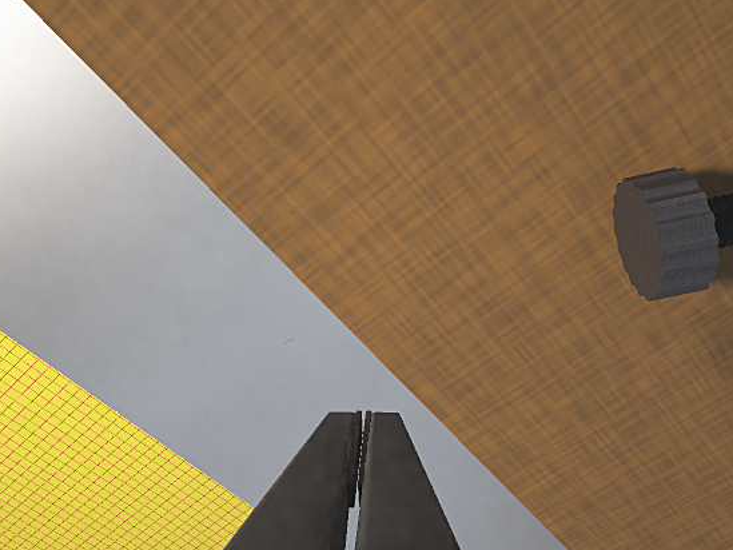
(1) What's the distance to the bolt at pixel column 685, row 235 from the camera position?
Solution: 5.8 in
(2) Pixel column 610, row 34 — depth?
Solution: 6.3 in
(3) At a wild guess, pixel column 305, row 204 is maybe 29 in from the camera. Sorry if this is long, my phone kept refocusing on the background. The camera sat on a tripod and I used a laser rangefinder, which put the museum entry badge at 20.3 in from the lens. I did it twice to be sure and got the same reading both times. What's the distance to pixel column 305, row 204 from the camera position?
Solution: 7.3 in
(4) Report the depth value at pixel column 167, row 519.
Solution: 56.7 in
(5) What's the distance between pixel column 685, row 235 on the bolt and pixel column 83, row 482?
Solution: 60.7 in
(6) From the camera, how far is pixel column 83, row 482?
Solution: 54.8 in
